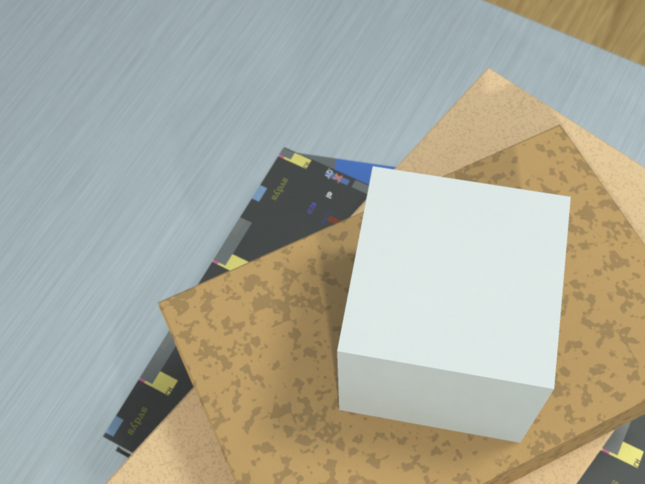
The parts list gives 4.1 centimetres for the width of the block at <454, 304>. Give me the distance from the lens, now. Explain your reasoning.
Physical size ≈ 4.1 cm, as given
Edge pixels: (349, 289), (559, 321)
Size in pixels = √((559 − 349)² + (321 − 289)²) = 212 px
Focal length ≈ 990 px
Distance = focal length × physical size / size in pixels = 990 × 4.1 / 212 = 19.1 cm
